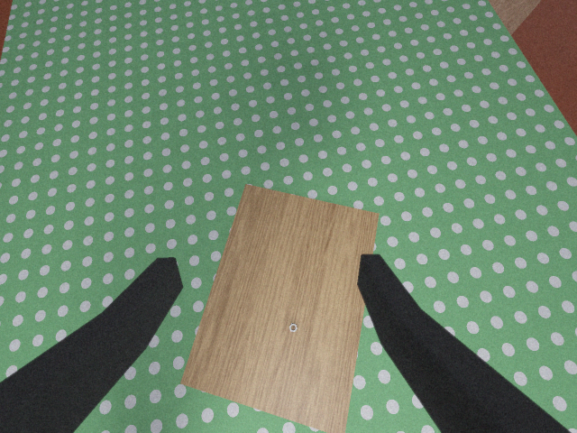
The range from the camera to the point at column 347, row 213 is 356mm.
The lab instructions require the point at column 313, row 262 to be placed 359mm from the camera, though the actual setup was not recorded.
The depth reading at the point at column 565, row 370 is 290mm.
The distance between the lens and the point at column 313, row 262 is 338mm.
